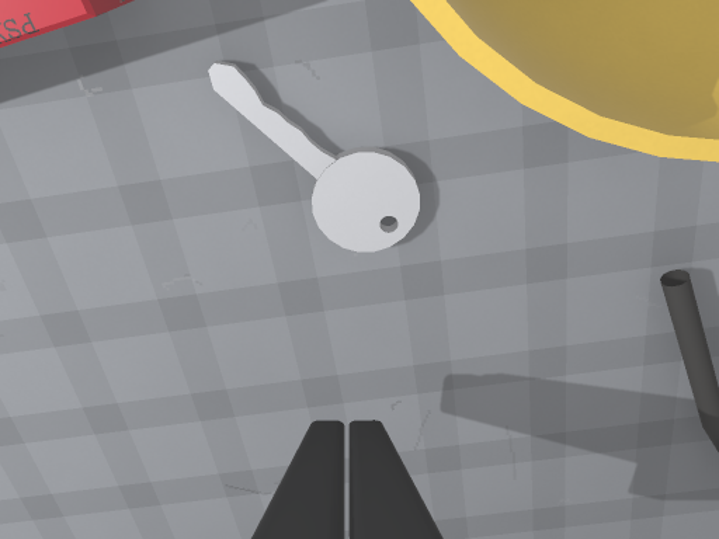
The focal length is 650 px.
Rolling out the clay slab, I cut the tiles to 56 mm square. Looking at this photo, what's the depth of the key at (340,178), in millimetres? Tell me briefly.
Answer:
Estimated at 135 millimetres.
